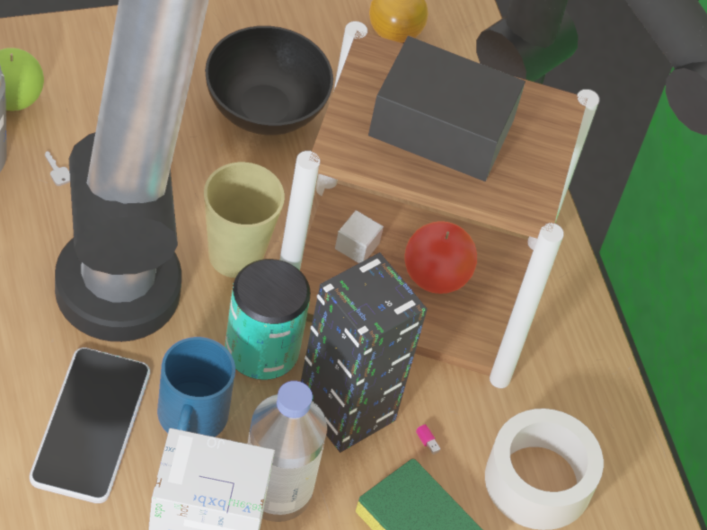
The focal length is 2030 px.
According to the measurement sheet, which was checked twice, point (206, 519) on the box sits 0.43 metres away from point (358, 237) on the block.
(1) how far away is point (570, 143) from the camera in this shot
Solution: about 1.89 metres
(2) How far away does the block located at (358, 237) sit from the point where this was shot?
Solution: about 2.05 metres
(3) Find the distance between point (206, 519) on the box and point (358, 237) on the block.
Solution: 0.43 metres
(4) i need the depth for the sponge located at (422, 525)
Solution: about 1.9 metres
